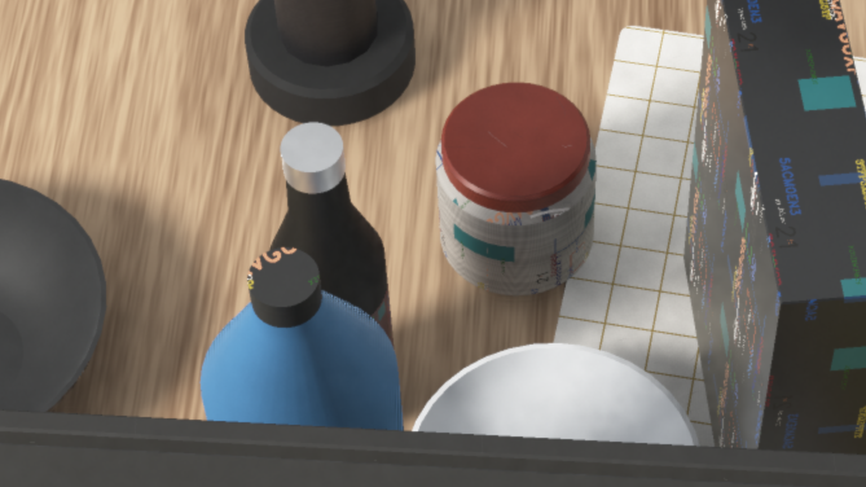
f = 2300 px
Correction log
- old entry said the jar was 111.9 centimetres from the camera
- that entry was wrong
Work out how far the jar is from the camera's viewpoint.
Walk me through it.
True size ≈ 8.7 cm
Opposite edges: (438, 188), (594, 188)
Size in the image = 594 - 438 = 156 px
Distance = focal length · true size / size in the image = 2300 · 8.7 / 156 = 128.3 cm
